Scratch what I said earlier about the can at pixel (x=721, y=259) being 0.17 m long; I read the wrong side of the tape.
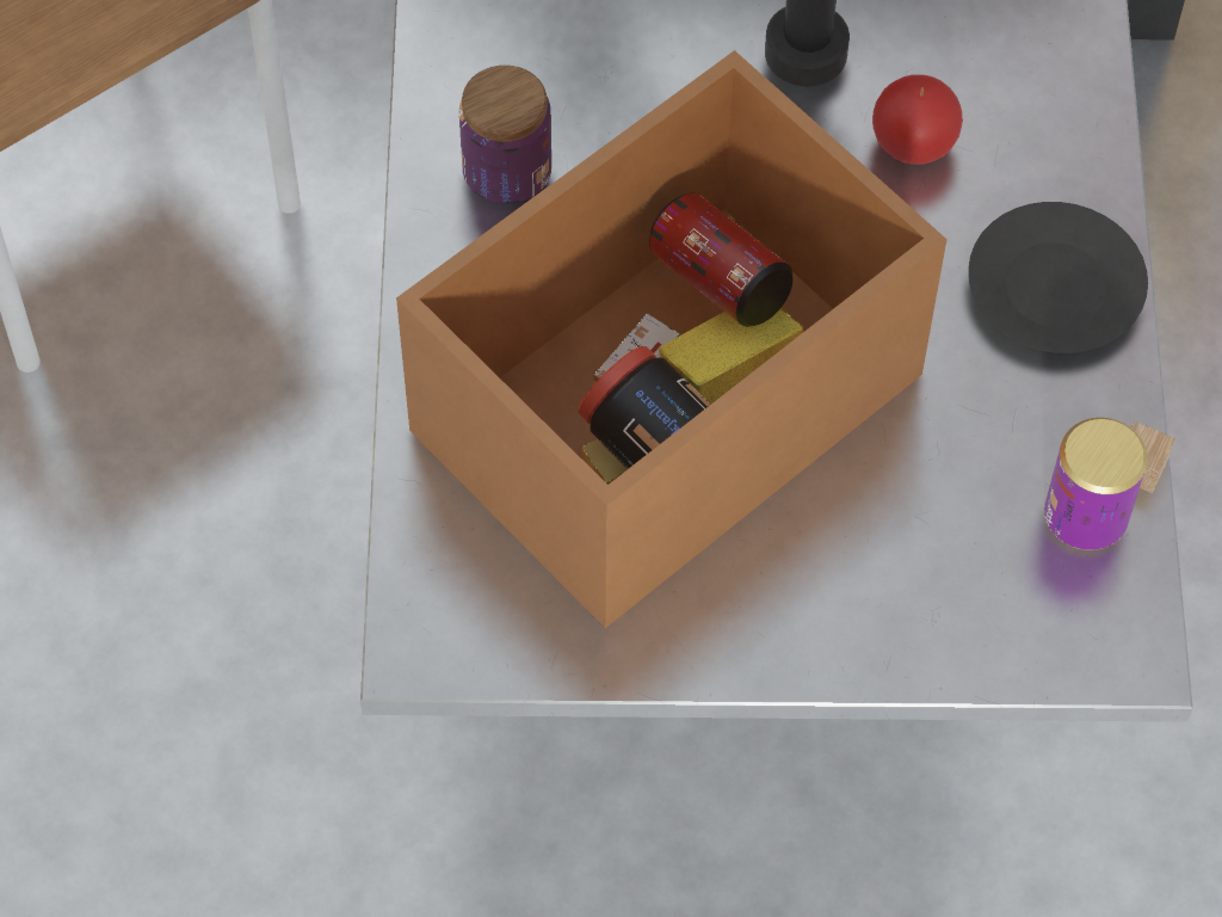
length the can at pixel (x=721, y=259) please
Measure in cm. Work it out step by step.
Distance from the camera ≈ 270.9 cm
Edge pixels: (660, 211), (781, 307)
Size in the image = √((781 - 660)² + (307 - 211)²) = 154 px
Focal length ≈ 3120 px
Physical size = distance from the camera · size in the image / focal length = 270.9 · 154 / 3120 = 13.4 cm
